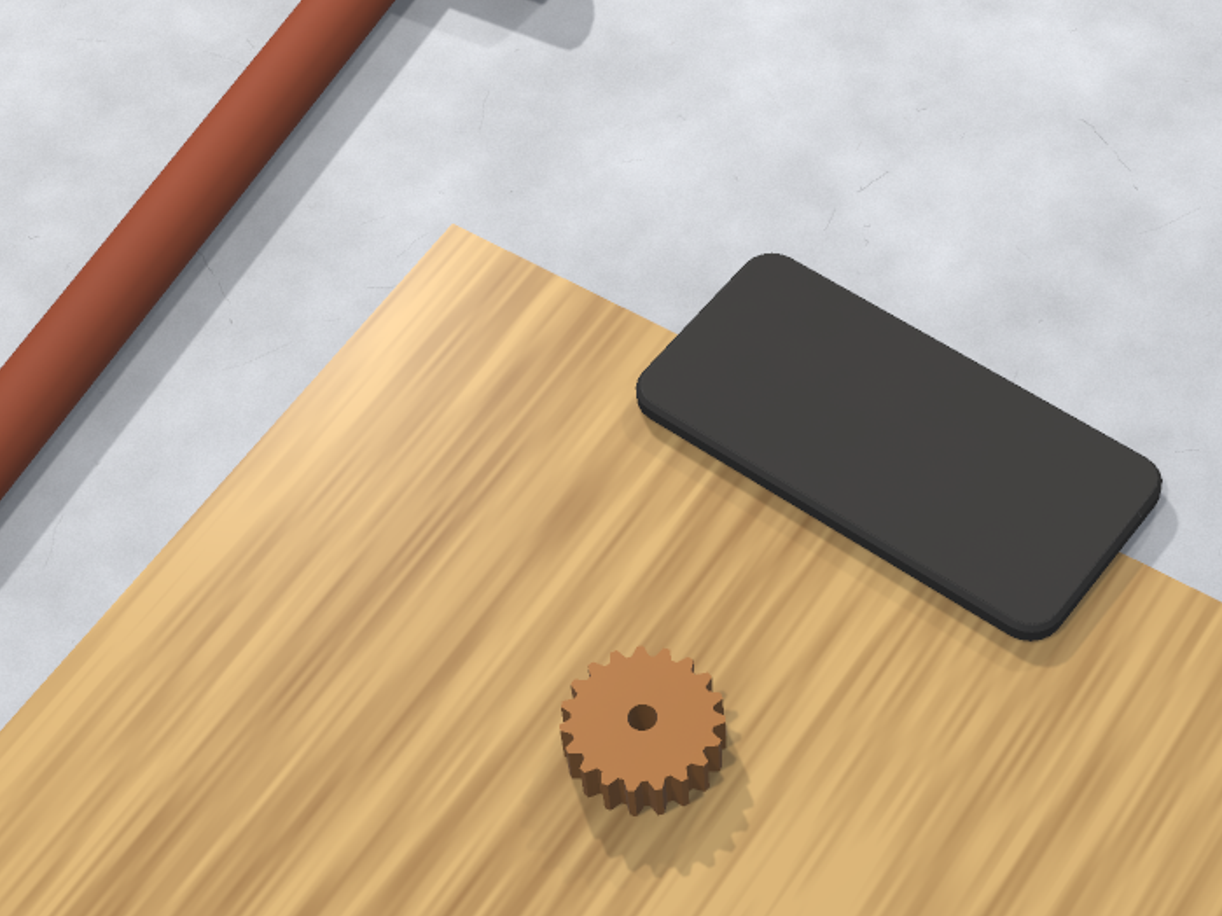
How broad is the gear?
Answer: Around 4.6 centimetres.
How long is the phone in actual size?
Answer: Around 15.5 centimetres.
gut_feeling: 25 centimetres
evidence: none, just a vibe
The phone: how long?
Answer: Around 15.5 centimetres.
